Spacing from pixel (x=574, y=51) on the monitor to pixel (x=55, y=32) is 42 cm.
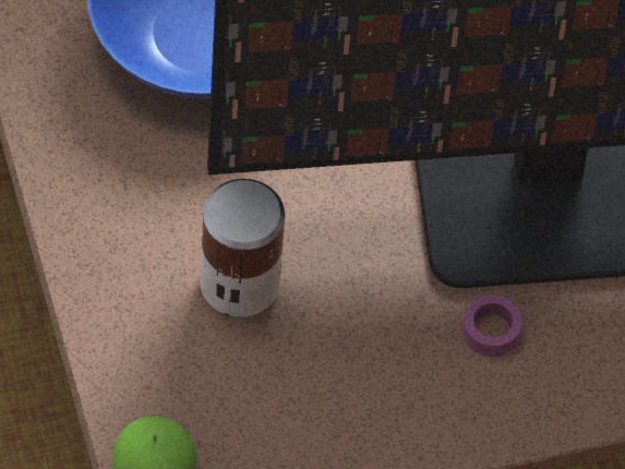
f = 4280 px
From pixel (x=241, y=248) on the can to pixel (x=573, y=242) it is 26 cm.
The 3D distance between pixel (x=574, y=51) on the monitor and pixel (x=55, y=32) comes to 42 cm.
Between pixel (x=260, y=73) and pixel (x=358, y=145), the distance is 12 cm.
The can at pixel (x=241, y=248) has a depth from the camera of 287 cm.
